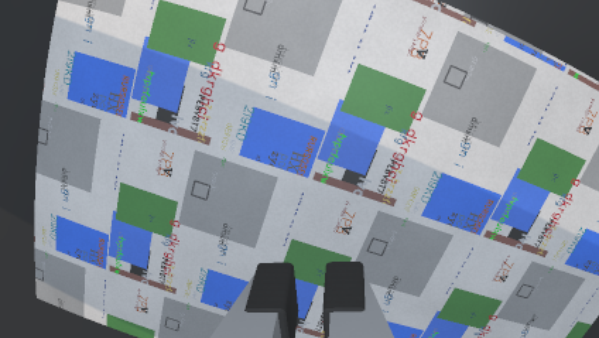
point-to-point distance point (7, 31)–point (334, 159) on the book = 13 centimeters
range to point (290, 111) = 13 centimeters
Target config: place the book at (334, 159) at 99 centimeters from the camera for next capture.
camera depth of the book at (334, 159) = 13 centimeters
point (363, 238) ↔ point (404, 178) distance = 2 centimeters
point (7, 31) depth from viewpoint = 15 centimeters
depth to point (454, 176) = 13 centimeters
